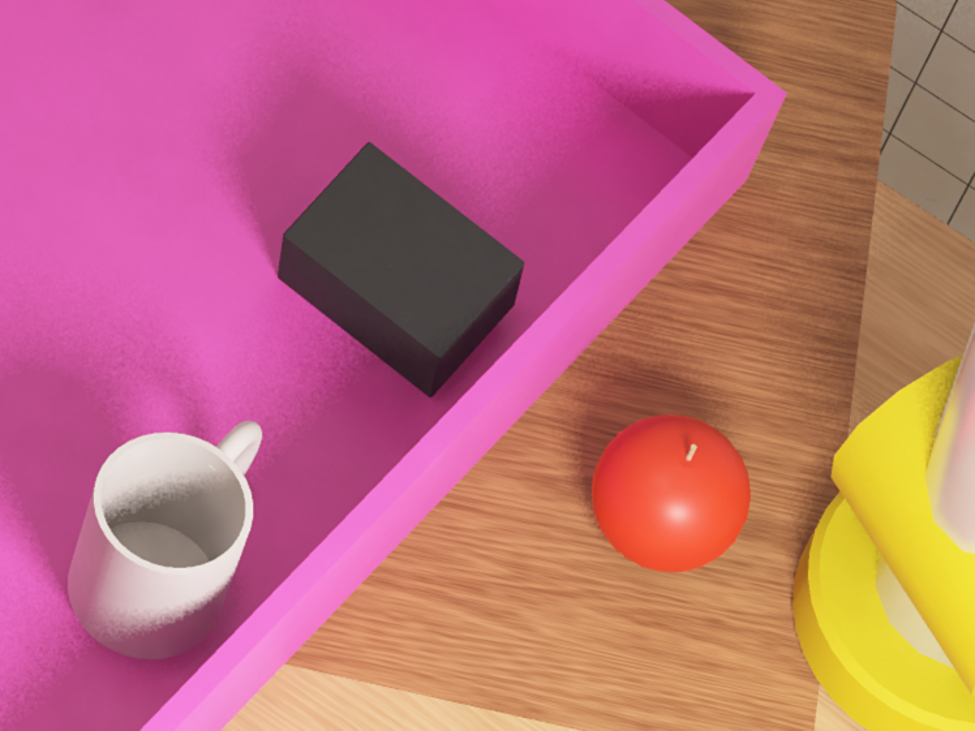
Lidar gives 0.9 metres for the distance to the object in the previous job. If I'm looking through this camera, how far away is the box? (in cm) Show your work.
True span: about 9.8 cm
Endpoints: (314, 201), (486, 336)
Span in pixels = sqrt((486 - 314)^2 + (336 - 201)^2) = 219 px
Focal length: about 5470 px
Depth = focal length * true span / span in pixels = 5470 * 9.8 / 219 = 244.8 cm
